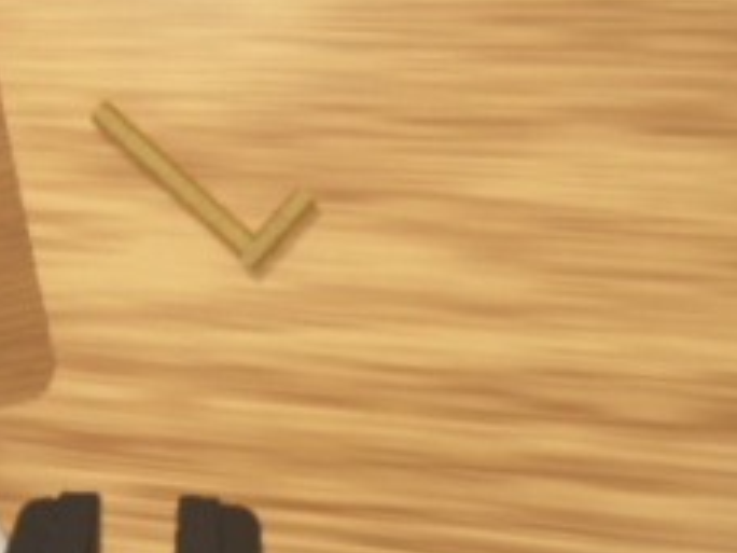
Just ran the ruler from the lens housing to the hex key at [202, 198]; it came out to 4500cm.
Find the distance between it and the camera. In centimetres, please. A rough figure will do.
I think there's been a mix-up: it looks like 25cm, not 4500cm.
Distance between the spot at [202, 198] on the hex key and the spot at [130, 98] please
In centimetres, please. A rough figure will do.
I get 3cm.
